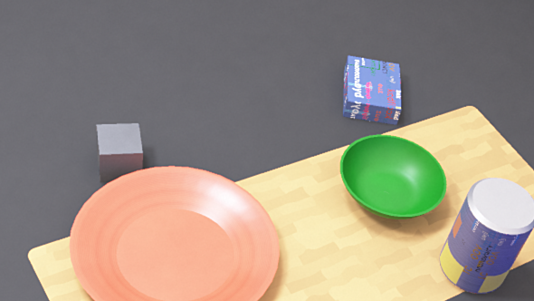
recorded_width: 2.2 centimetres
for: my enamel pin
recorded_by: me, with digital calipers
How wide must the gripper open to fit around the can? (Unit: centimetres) 7.1 centimetres
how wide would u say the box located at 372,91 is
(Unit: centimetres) 6.9 centimetres
